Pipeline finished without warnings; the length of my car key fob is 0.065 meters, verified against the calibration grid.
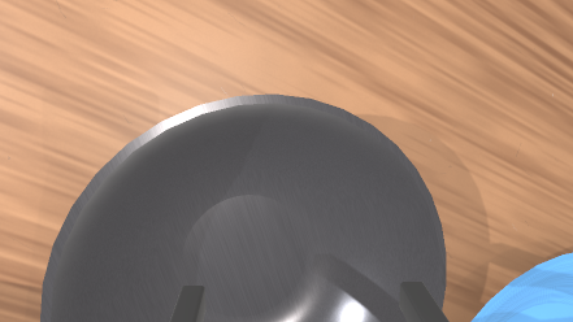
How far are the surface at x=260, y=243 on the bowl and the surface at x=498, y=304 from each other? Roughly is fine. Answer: My estimate is 0.13 meters.
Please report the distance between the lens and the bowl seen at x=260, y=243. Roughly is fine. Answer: Roughly 0.18 meters from the viewpoint.
